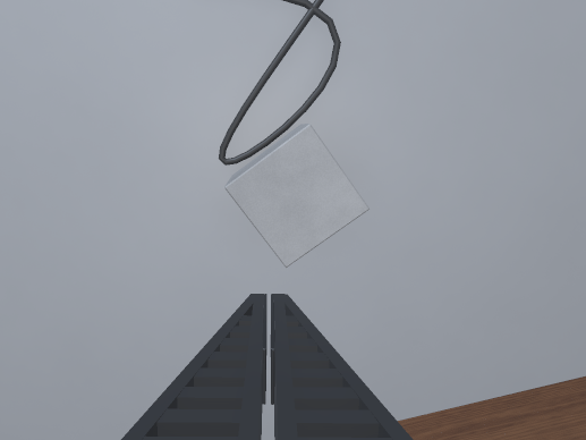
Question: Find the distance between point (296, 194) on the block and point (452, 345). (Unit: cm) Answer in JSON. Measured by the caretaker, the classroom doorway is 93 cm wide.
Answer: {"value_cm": 18.2}

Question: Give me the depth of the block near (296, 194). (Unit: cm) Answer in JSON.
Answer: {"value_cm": 21.5}

